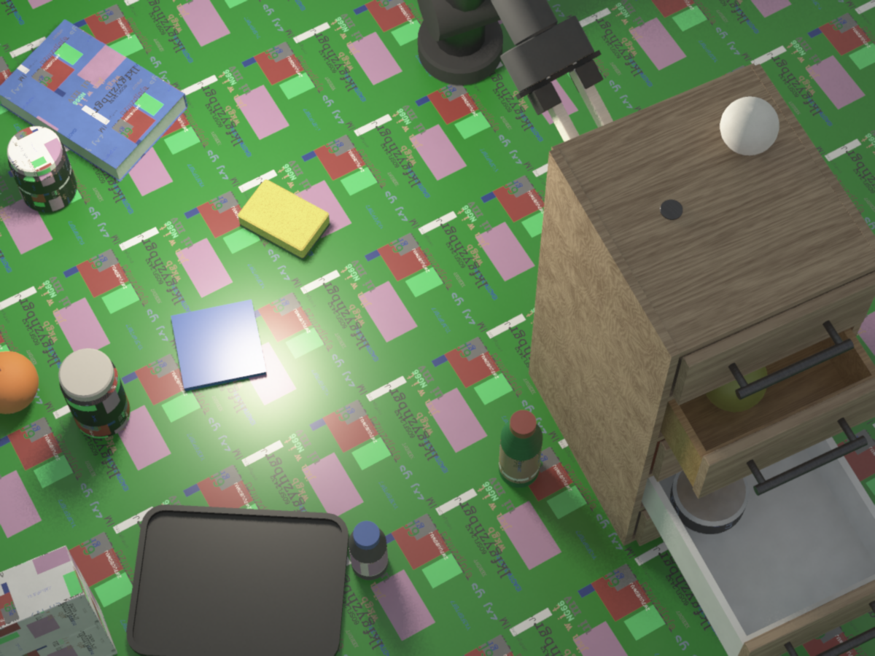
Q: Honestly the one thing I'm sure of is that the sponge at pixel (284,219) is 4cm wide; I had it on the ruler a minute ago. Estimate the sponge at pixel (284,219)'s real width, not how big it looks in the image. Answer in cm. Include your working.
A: Real span ≈ 4.0 cm, as given
No estimate is needed, so the answer is 4.0 cm.
